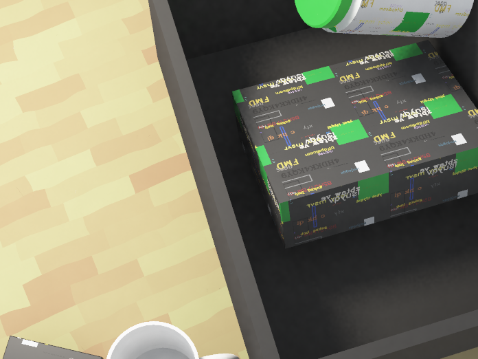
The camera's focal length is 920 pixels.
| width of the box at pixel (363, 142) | 224 millimetres. |
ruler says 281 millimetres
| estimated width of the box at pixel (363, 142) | 281 millimetres. |
